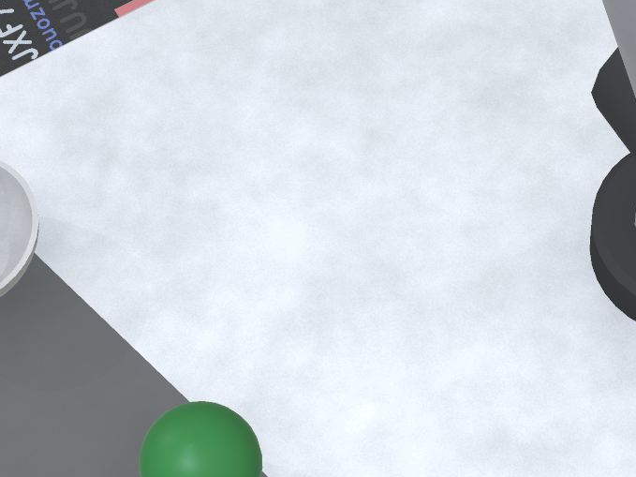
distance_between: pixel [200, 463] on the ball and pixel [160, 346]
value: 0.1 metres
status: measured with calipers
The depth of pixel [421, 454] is 0.87 metres.
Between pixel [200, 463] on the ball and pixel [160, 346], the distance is 0.1 metres.
